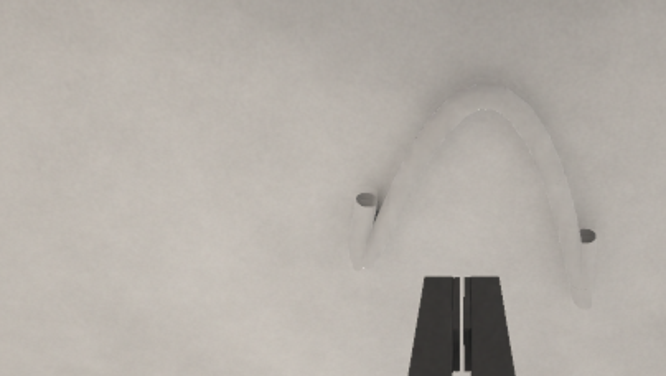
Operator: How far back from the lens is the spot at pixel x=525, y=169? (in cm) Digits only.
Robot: 12.5
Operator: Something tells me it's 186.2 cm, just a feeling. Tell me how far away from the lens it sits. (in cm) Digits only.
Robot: 12.5
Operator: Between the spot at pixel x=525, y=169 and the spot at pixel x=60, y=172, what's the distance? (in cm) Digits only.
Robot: 11.4
